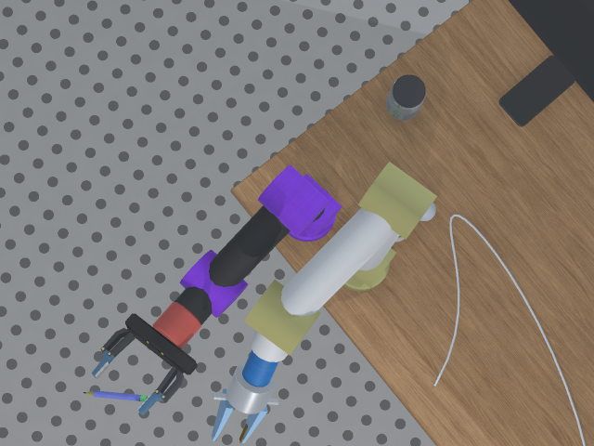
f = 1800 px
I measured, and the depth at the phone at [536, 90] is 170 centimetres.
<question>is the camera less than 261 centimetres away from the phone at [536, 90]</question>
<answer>Yes</answer>
